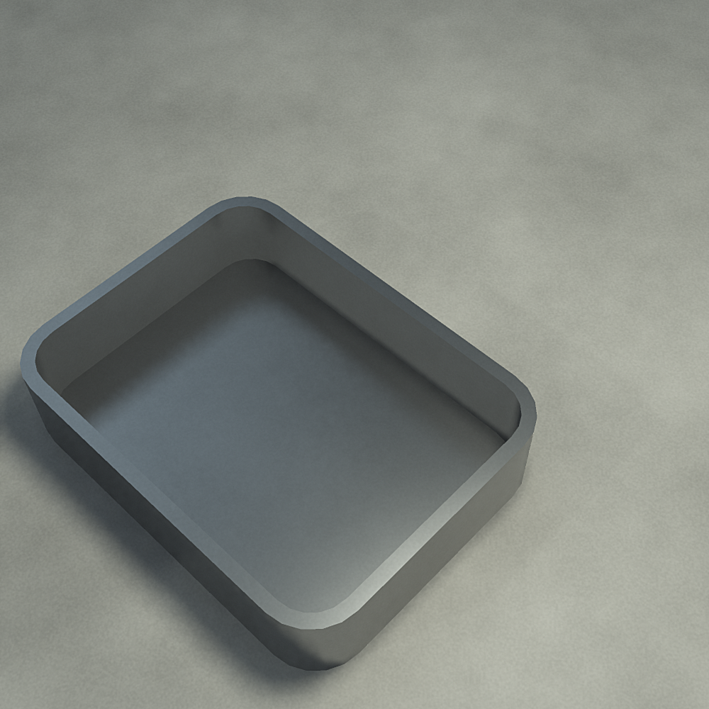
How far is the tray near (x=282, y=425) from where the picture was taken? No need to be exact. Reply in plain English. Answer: It's about 31 centimetres away.
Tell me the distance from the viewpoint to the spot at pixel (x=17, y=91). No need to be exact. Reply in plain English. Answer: Depth: 40 centimetres.
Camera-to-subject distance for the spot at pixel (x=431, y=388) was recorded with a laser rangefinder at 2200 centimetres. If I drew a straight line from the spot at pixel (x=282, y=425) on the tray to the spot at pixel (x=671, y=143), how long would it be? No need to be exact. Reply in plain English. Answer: roughly 18 centimetres
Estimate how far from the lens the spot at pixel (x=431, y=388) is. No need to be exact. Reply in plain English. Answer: Roughly 32 centimetres. The 2200 centimetres figure must have the wrong number or unit.
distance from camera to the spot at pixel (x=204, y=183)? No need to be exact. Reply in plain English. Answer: The spot at pixel (x=204, y=183) sits about 37 centimetres away.
